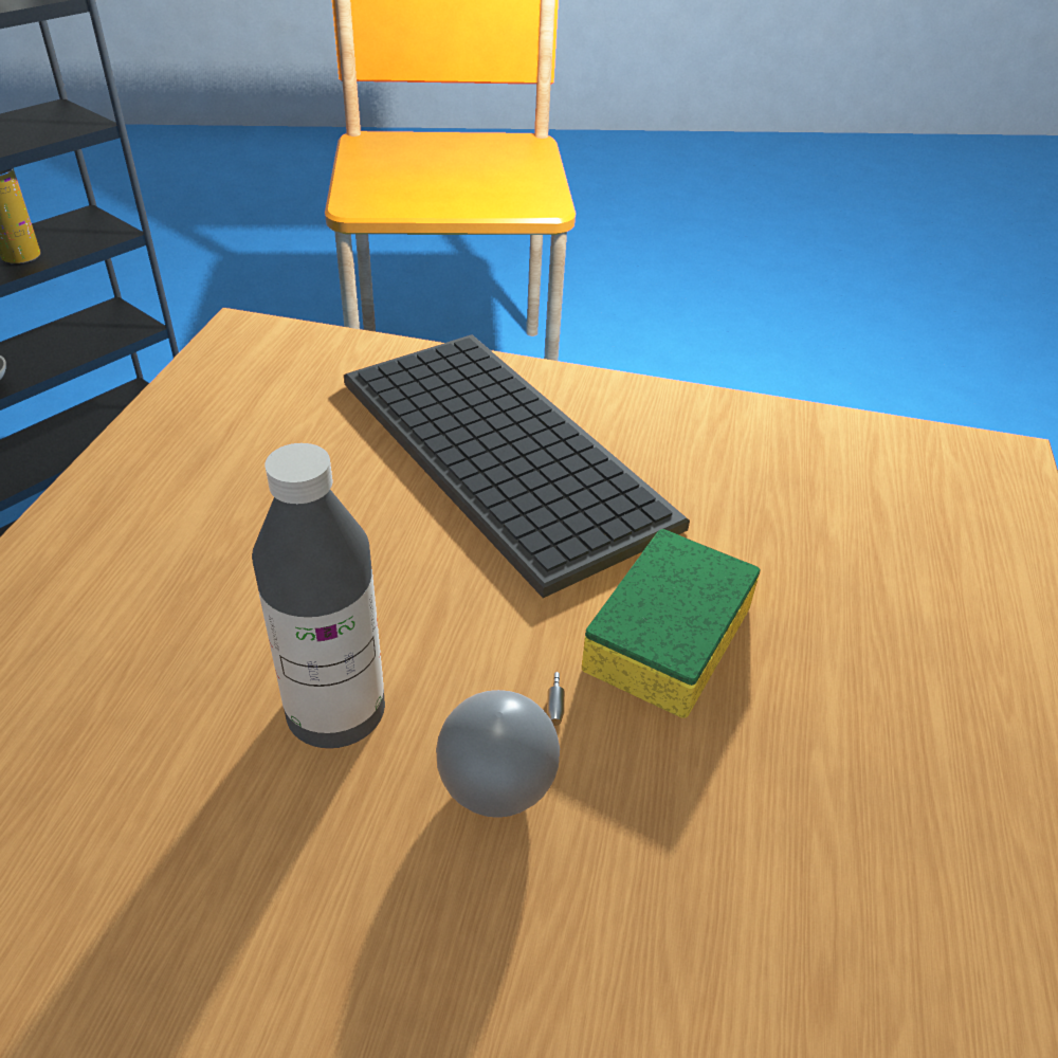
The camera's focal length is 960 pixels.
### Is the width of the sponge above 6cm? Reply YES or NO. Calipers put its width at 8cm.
YES

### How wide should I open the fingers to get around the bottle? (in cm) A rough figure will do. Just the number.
6

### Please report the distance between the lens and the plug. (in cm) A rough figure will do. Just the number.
60

